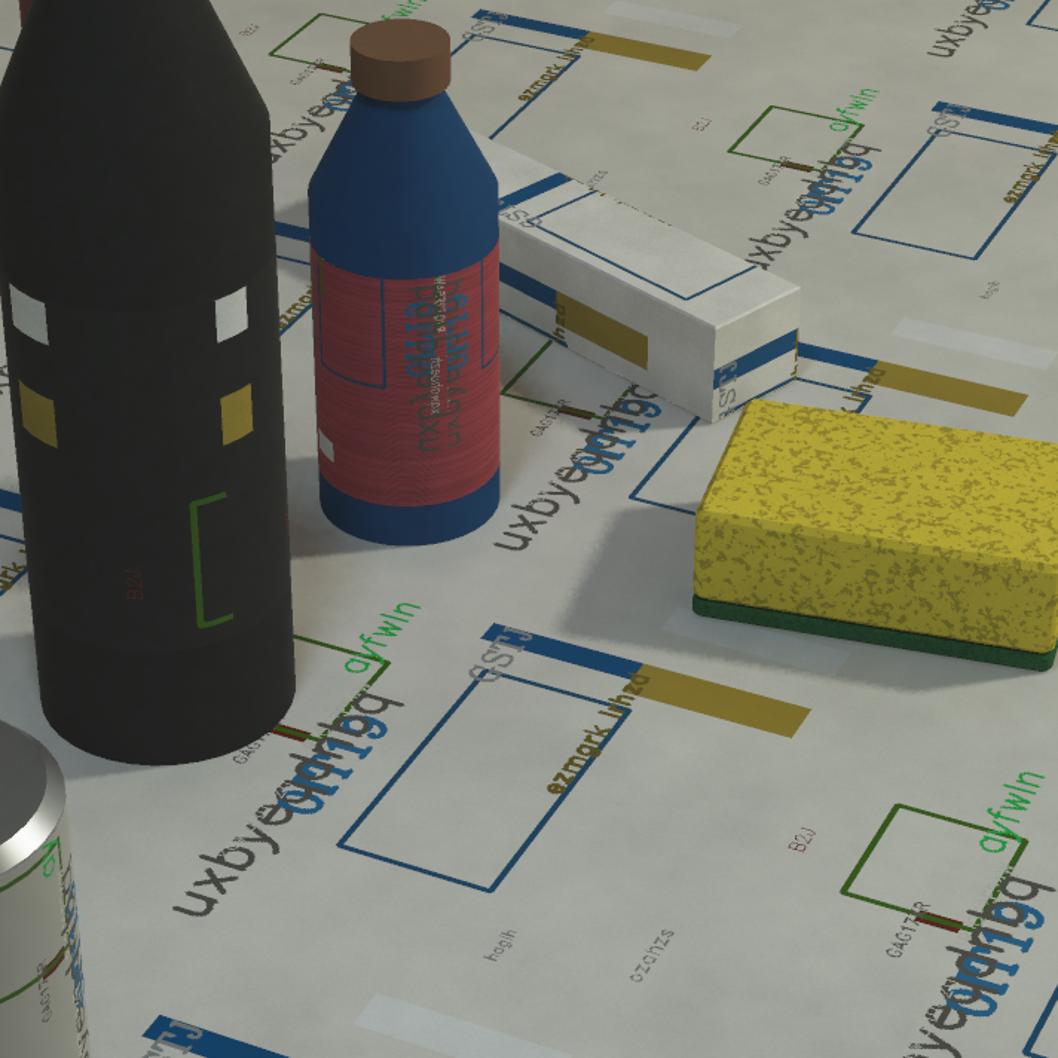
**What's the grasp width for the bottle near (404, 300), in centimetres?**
about 5.7 cm

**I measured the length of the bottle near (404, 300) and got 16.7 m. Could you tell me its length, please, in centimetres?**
I think there's been a mix-up: it looks like 16.7 cm, not 16.7 m.

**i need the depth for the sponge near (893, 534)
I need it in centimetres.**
about 101.5 cm

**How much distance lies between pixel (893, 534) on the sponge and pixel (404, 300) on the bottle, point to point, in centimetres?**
about 16.3 cm

